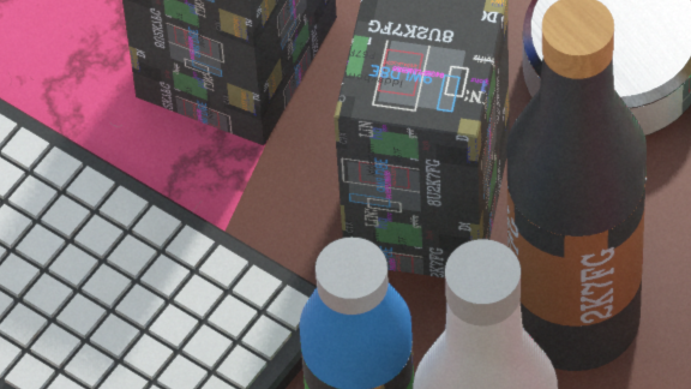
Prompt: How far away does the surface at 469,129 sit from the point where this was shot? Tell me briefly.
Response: 6.3 ft or so.

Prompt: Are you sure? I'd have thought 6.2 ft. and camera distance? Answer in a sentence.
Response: I'd estimate 6.3 ft.

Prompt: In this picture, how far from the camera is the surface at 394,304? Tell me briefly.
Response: Approximately 6.2 ft.

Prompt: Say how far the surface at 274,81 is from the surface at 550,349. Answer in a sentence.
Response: I get 0.6 ft.

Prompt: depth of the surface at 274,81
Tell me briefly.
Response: Looks like 6.7 ft.

